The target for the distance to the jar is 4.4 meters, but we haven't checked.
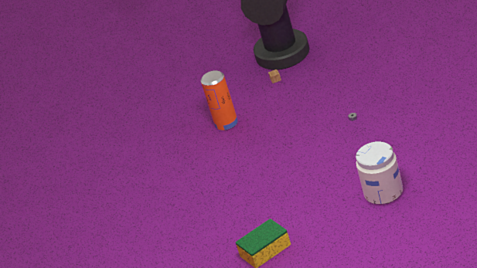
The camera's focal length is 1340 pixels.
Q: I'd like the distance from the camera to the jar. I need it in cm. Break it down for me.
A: Actual size ≈ 12.2 cm
Edge pixels: (371, 143), (386, 202)
Apparent size = √((386 − 371)² + (202 − 143)²) = 61 px
Depth = focal length × actual size ÷ apparent size = 1340 × 12.2 ÷ 61 = 268.0 cm
